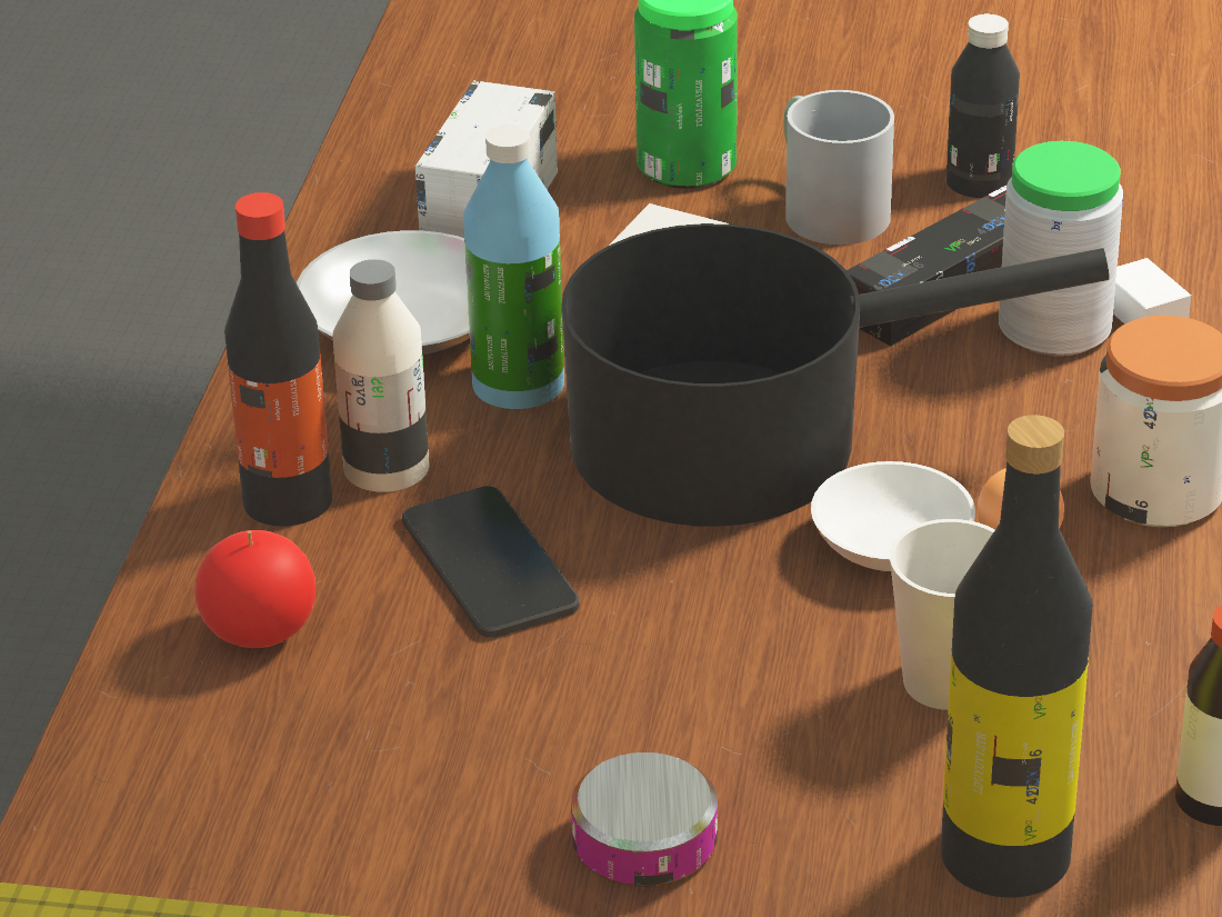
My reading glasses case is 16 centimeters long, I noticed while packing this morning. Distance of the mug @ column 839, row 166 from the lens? roughly 236 centimeters
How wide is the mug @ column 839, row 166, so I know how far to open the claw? roughly 8 centimeters
